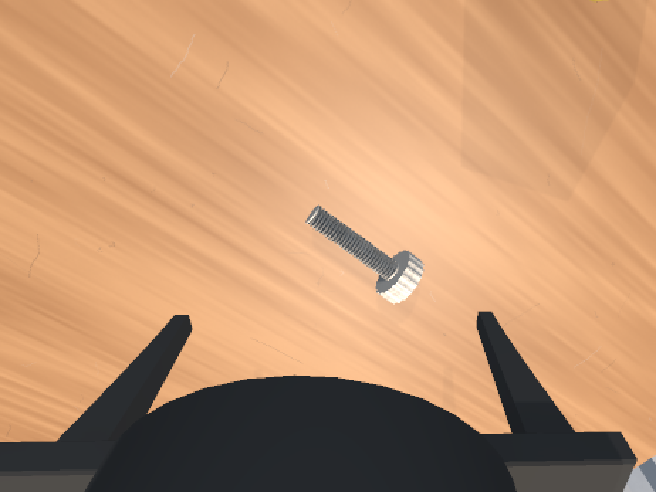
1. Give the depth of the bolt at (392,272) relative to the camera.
14.9 cm.
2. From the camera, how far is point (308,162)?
14.7 cm.
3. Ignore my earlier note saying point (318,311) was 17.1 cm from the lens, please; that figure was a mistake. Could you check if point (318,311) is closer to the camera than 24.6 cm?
Yes.
